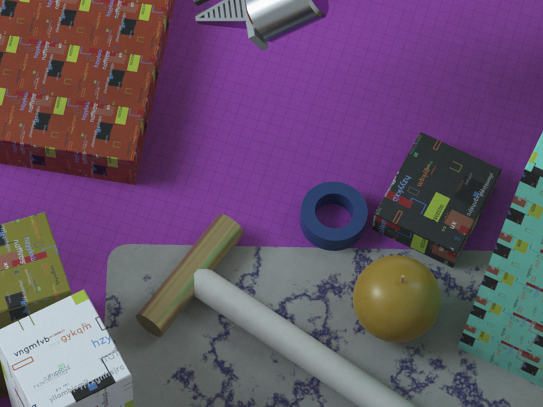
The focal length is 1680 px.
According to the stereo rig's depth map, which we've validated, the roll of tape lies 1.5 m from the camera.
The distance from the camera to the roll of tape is 1.5 m.
